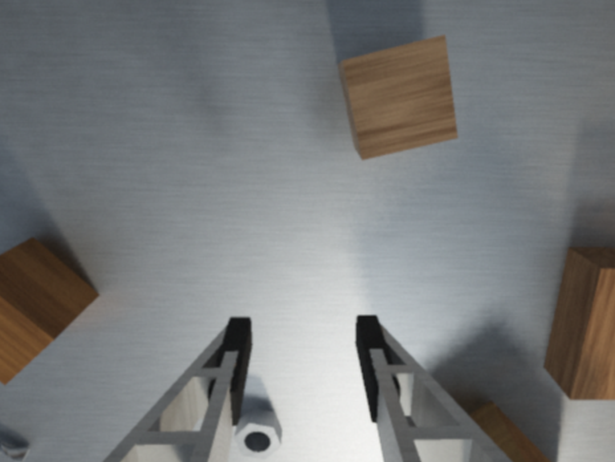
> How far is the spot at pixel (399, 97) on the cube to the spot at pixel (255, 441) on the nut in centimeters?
16.8 cm
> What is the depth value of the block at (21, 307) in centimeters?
15.2 cm
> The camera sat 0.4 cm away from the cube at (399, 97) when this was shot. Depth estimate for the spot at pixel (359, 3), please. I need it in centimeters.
14.8 cm
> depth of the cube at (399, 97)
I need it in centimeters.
Roughly 12.9 cm. The 0.4 cm figure must have the wrong number or unit.
